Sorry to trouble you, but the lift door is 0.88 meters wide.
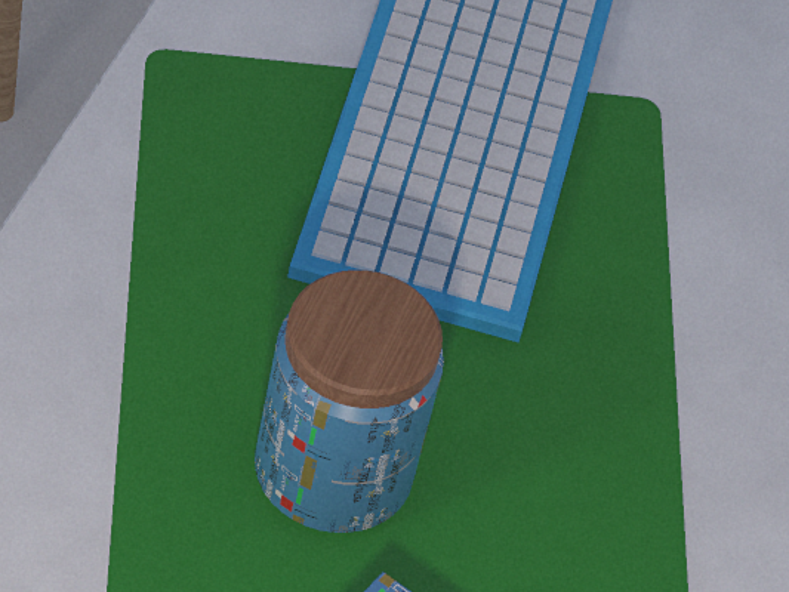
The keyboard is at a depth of 1.81 meters.
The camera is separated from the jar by 1.55 meters.
